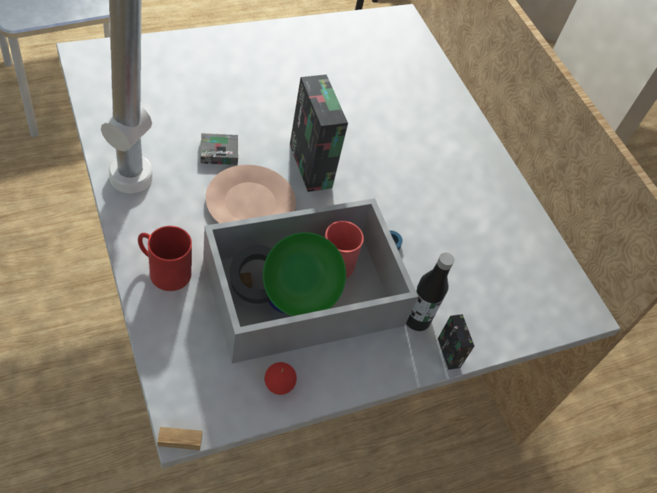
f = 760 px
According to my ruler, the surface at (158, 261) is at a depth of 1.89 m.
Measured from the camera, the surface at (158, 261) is 1.89 m away.
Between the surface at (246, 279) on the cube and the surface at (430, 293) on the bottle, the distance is 0.49 m.
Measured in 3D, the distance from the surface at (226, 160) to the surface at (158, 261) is 0.49 m.
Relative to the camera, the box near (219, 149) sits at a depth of 2.26 m.
